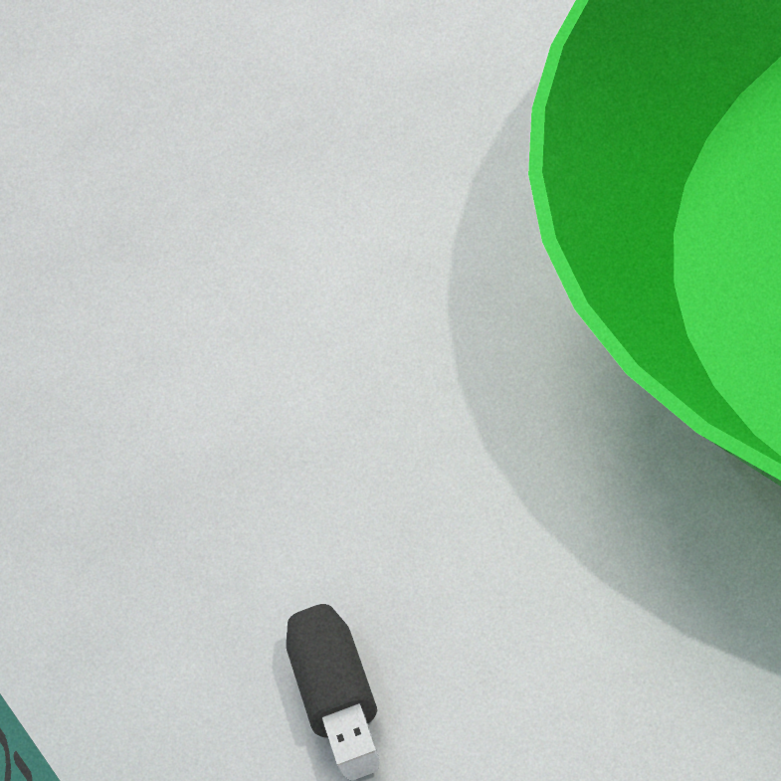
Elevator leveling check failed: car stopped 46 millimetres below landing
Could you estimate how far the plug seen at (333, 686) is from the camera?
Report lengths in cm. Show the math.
Actual span ≈ 1.4 cm
Opposite edges: (304, 703), (368, 681)
Span in pixels = √((368 - 304)² + (703 - 681)²) = 68 px
Focal length ≈ 1990 px
Distance from the camera = focal length × actual span / span in pixels = 1990 × 1.4 / 68 = 41.0 cm
